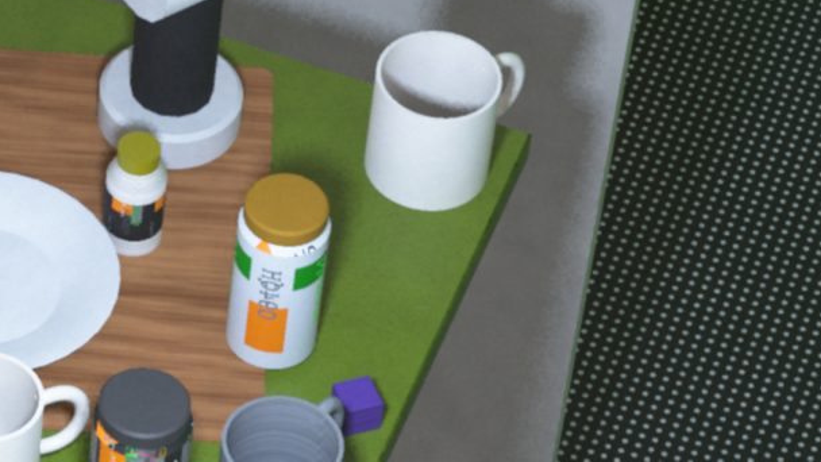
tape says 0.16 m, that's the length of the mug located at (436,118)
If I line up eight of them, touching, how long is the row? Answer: 1.28 m
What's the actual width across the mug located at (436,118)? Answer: 0.11 m
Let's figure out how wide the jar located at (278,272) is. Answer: 0.08 m
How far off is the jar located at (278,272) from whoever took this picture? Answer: 4.54 m
